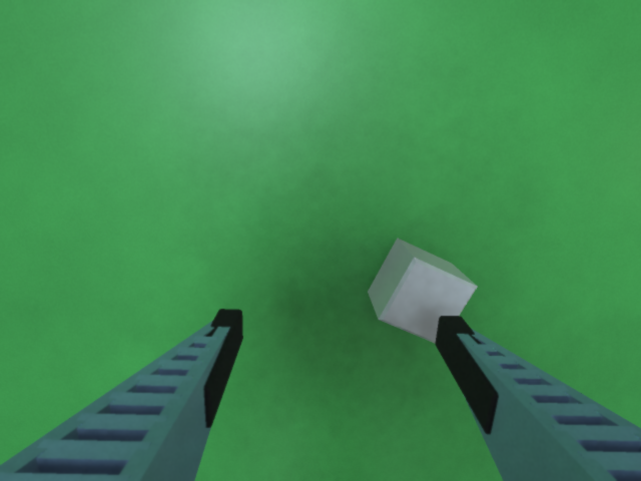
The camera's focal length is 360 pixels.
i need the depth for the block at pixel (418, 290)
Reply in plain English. Roughly 13.3 cm.
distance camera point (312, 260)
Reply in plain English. I'd say 15.7 cm.
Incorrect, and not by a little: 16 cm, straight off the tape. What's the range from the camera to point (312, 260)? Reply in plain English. That's 16 cm.
